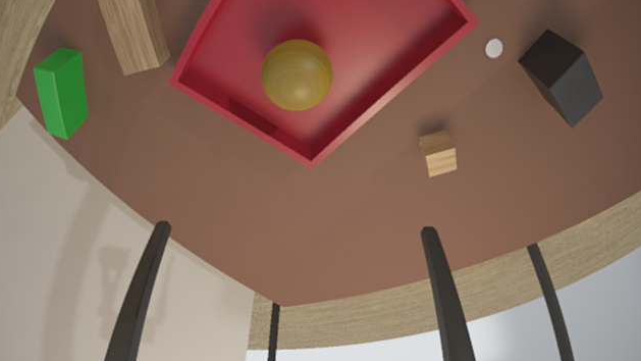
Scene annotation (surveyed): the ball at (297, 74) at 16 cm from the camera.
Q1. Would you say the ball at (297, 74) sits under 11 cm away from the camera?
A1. No

